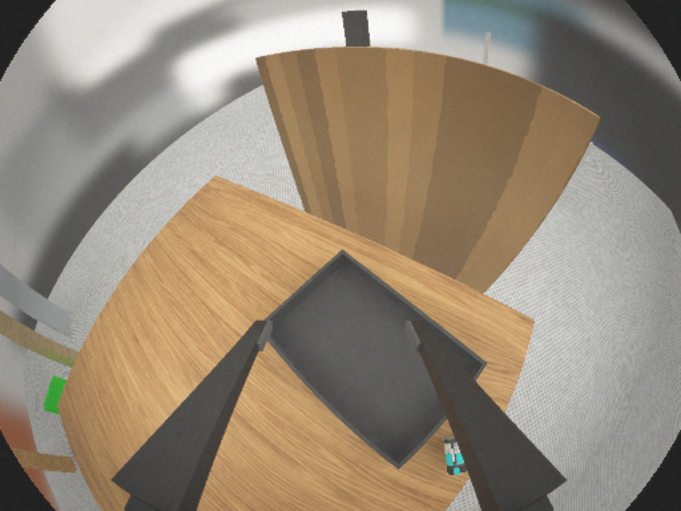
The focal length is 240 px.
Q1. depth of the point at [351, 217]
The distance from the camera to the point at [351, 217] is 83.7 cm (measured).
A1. 83.7 cm

